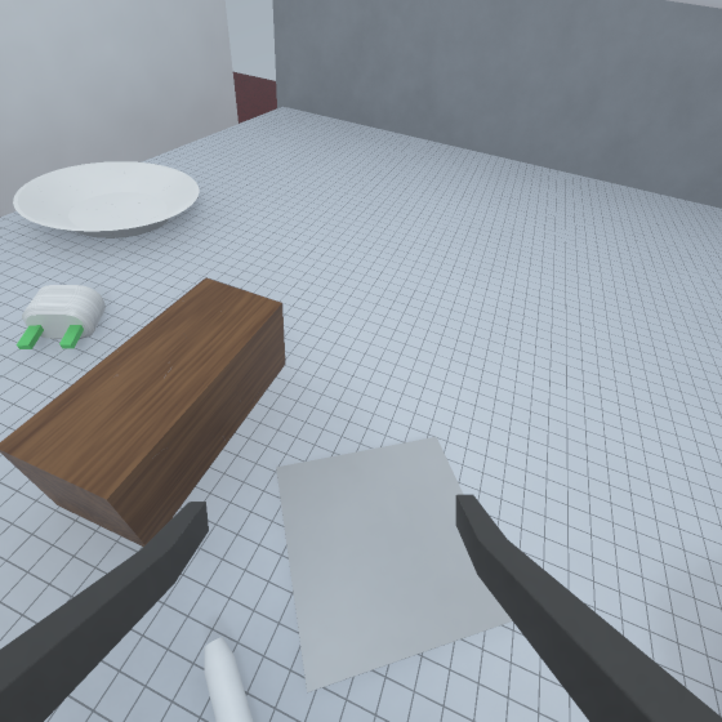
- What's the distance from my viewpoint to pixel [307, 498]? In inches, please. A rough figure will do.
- 7 in.
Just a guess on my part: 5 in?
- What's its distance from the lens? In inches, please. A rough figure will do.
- 7 in.
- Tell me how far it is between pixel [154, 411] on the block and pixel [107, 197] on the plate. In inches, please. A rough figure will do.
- 13 in.
